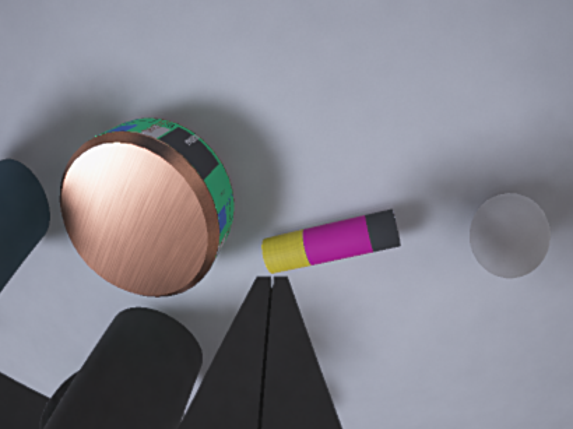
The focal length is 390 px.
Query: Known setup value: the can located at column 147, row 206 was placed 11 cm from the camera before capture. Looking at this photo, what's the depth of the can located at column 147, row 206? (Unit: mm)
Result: 110 mm
